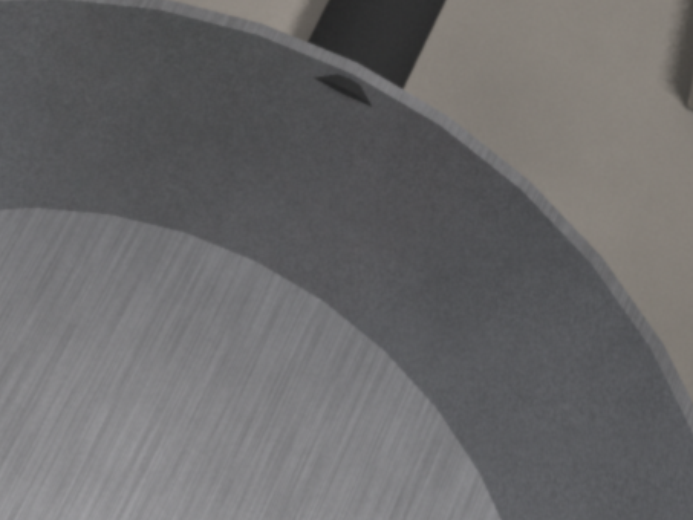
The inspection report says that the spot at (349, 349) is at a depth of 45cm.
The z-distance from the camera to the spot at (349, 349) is 45cm.
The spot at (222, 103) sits 43.9cm from the camera.
